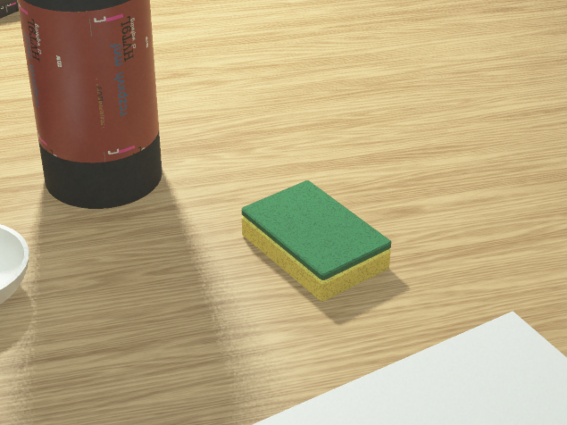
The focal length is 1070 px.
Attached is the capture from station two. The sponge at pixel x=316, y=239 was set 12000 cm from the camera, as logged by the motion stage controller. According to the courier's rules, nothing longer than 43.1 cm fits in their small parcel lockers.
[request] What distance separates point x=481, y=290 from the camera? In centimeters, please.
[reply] Approx. 70.6 cm.
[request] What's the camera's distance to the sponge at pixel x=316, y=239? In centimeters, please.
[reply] I think there's been a mix-up: it looks like 70.9 cm, not 12000 cm.
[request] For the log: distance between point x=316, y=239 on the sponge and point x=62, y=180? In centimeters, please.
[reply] Approx. 19.4 cm.
